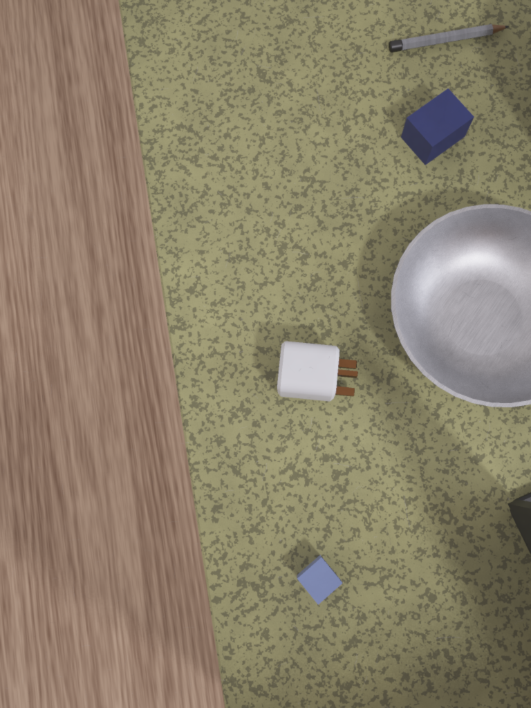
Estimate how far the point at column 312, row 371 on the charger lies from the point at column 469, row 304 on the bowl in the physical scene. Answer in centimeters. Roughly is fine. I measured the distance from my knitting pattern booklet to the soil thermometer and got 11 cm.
Straight line: 15 cm.

